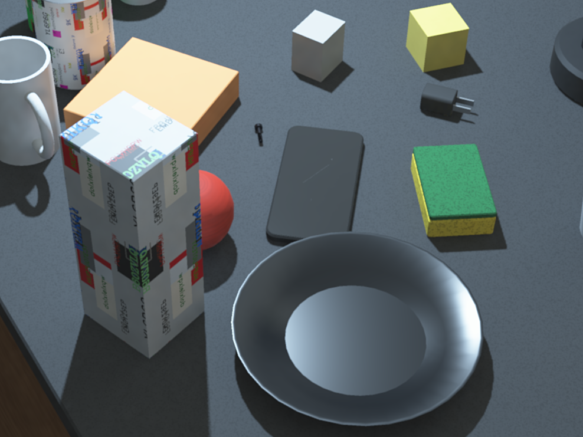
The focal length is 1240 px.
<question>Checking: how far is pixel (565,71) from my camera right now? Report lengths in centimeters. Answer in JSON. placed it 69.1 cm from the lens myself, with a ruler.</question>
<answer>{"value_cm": 69.1}</answer>
